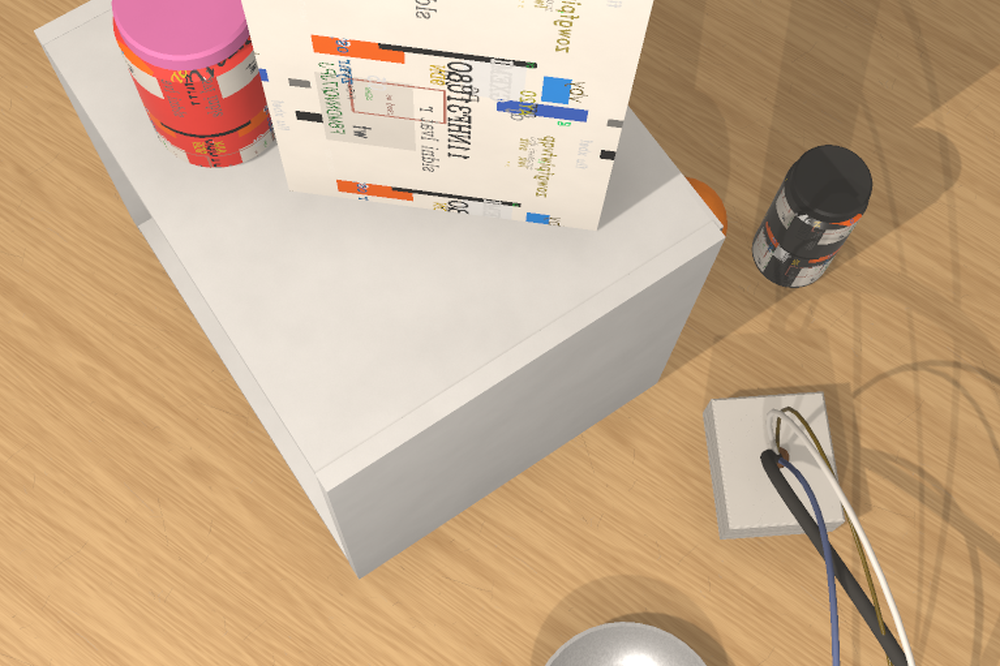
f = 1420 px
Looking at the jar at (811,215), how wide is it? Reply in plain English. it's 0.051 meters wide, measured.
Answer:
0.051 meters
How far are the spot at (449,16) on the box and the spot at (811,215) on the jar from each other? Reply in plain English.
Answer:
0.405 meters
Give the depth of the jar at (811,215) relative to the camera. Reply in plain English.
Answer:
It's 0.885 meters away.
